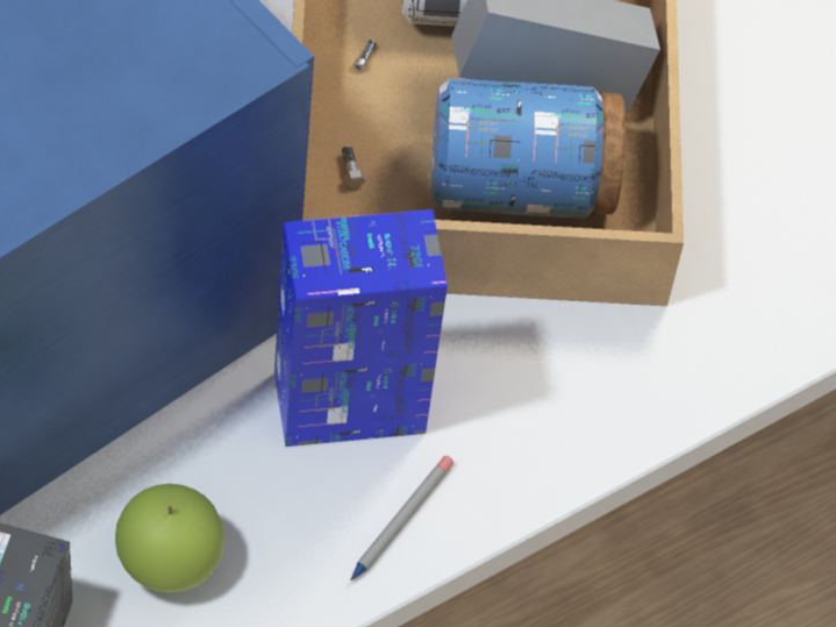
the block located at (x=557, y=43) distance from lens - 6.7 ft
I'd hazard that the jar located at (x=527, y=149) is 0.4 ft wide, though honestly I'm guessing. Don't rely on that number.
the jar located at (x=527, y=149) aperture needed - 0.3 ft
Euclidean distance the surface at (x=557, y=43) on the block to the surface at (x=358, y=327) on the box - 1 ft
